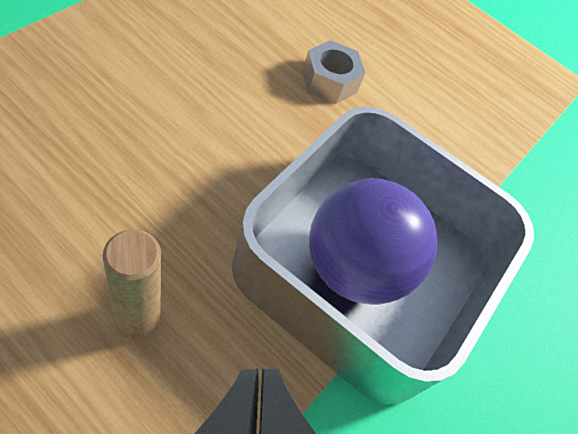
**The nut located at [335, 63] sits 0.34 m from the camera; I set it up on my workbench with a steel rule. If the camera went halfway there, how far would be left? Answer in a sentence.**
It works out to 0.17 m.

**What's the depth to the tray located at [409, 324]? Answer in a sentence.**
Along the camera's viewing axis, the tray located at [409, 324] is 0.261 m out.

